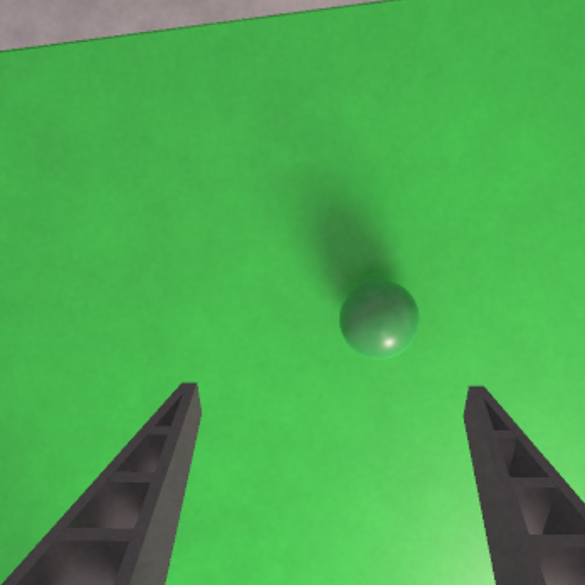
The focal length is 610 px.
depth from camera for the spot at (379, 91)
It's about 42.6cm away.
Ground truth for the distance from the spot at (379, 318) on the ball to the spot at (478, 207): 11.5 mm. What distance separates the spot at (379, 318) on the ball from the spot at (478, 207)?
11.5 mm can't be right. It looks like about 11.5cm.
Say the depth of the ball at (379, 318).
Maybe 40cm.
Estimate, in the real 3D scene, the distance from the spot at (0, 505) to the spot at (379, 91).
Straight line: 44.8cm.
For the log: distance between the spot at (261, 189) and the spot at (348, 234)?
About 7.2cm, straight-line.
